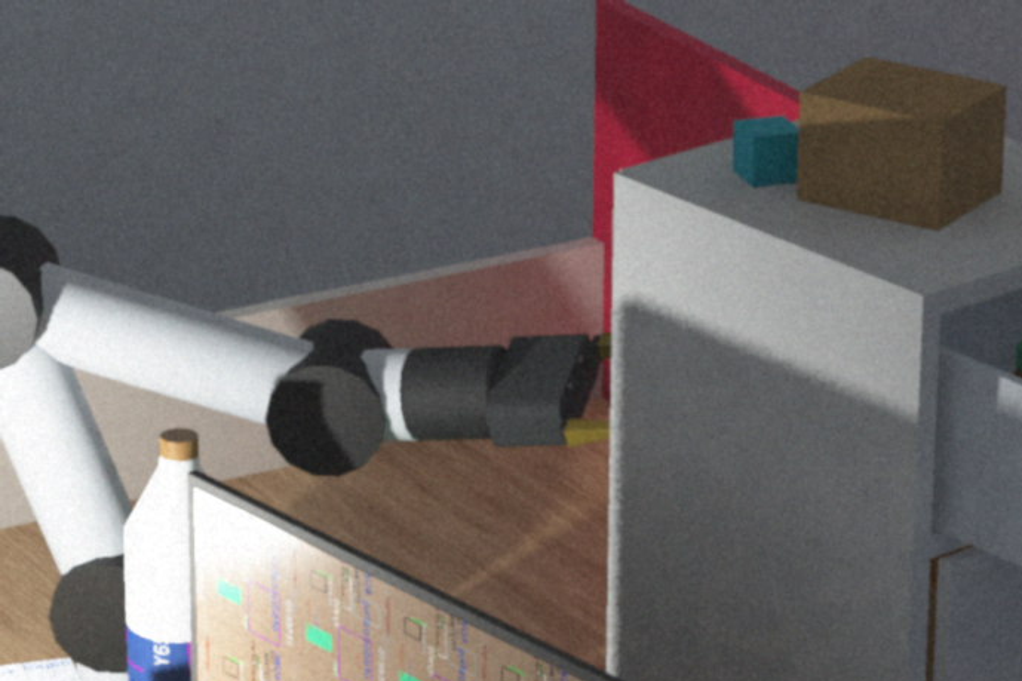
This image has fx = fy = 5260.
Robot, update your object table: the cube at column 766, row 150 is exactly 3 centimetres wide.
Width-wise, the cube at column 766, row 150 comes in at 3 centimetres.
